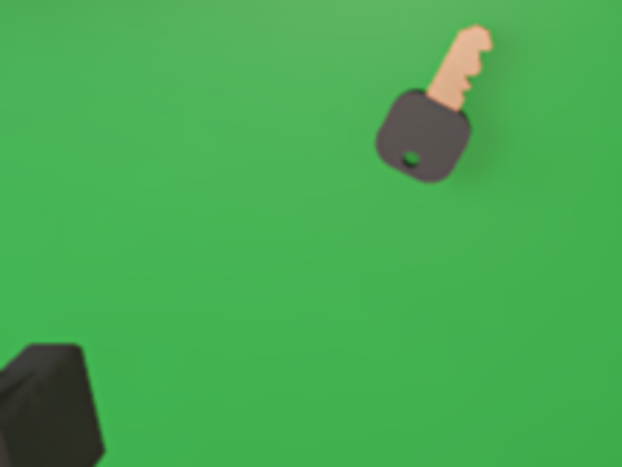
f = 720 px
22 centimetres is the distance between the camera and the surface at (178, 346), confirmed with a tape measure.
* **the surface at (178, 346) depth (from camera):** 22 centimetres
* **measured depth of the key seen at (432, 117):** 16.9 centimetres
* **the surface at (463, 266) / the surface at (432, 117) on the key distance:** 4.3 centimetres
